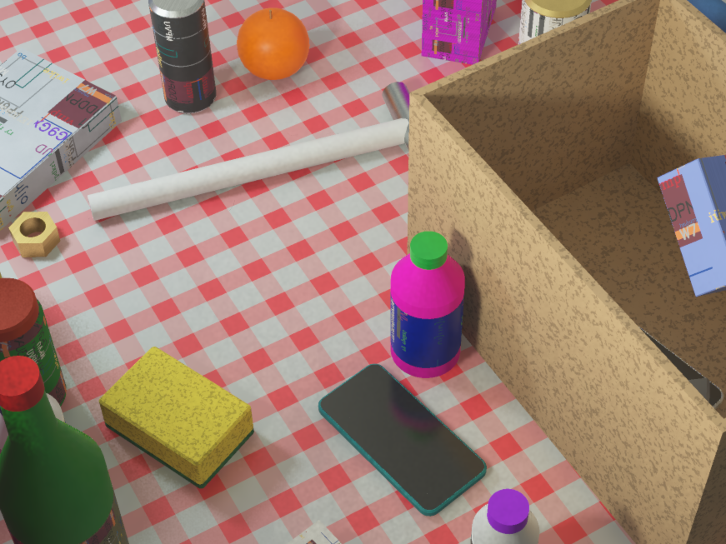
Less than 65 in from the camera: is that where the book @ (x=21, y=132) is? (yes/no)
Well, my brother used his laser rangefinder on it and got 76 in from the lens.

No.

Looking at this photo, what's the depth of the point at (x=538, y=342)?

62.3 in.

